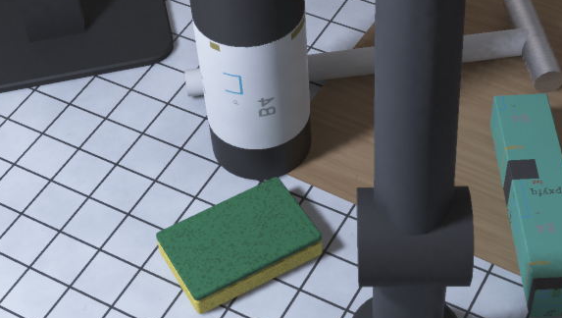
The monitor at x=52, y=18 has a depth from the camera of 101.4 cm.
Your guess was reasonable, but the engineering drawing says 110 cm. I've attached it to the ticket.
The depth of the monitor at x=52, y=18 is 110 cm.
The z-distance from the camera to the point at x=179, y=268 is 89.5 cm.
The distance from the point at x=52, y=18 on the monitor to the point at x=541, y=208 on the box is 53.6 cm.
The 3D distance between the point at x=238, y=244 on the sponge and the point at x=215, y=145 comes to 12 cm.
